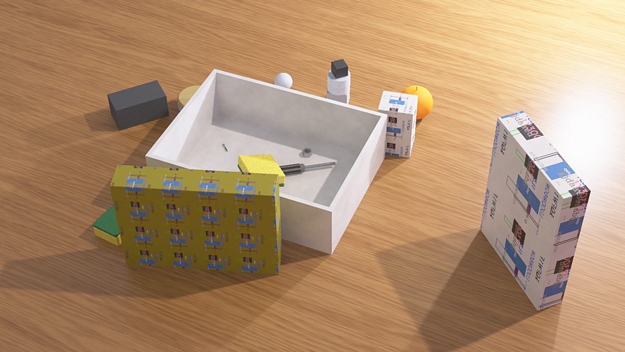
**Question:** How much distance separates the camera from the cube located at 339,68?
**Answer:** 7.2 feet.

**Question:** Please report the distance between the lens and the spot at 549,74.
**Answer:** 7.7 feet.

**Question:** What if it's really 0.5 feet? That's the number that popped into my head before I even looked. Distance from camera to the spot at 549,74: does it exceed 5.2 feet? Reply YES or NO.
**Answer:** YES.

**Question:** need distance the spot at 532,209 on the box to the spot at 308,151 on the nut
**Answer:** 1.9 feet.

